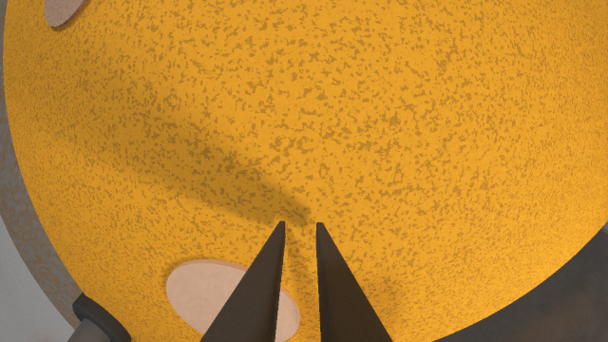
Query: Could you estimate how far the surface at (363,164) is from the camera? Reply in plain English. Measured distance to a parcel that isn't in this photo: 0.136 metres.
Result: Maybe 0.106 metres.
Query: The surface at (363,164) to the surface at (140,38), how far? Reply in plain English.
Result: approx 0.132 metres
